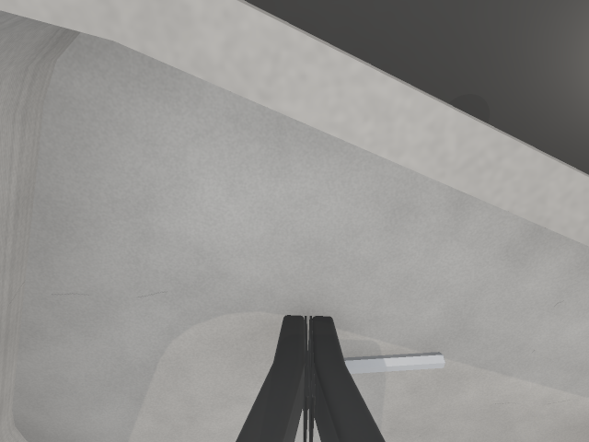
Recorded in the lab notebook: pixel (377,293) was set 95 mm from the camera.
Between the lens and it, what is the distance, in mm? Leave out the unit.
95
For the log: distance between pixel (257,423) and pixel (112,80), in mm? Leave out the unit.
68
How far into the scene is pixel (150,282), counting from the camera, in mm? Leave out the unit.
88
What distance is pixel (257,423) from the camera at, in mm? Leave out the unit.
66
